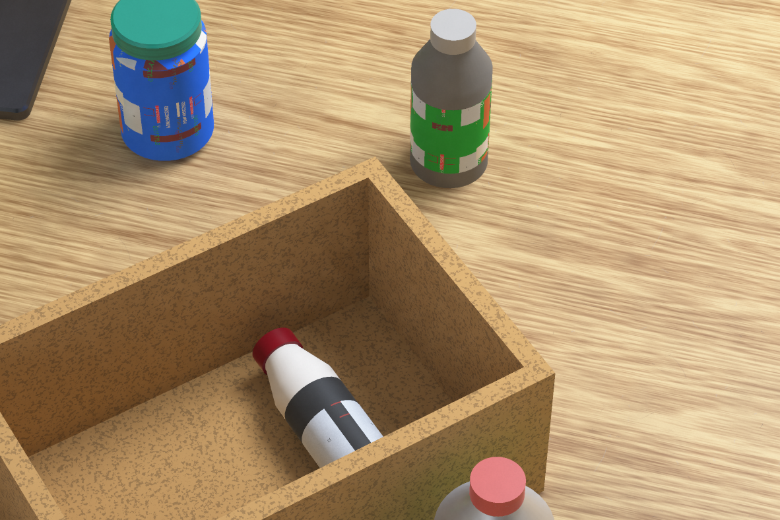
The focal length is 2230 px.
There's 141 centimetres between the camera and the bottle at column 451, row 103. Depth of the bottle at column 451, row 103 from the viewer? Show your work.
Depth = 141.0 cm, as given
No estimate is needed, so the answer is 141.0 cm.
